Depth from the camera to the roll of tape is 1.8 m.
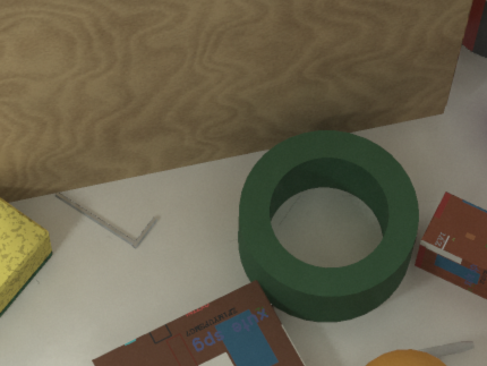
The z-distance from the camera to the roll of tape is 1.8 m.
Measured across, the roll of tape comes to 0.15 m.
